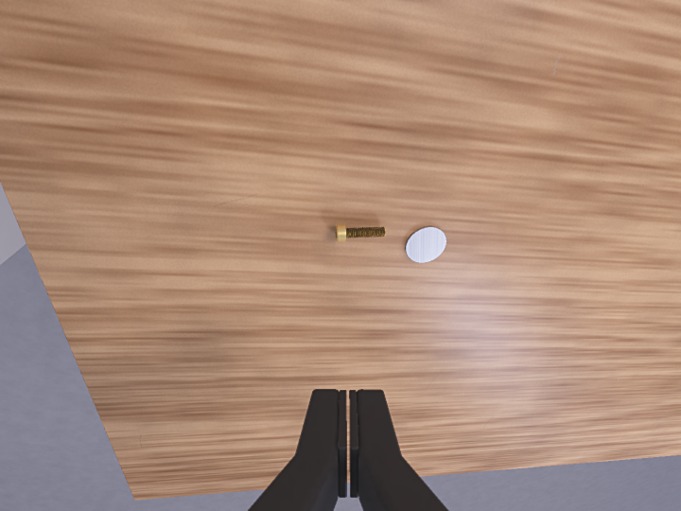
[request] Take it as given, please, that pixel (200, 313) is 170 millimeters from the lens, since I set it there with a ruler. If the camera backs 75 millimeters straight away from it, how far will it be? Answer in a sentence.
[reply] That would be 245 millimeters.
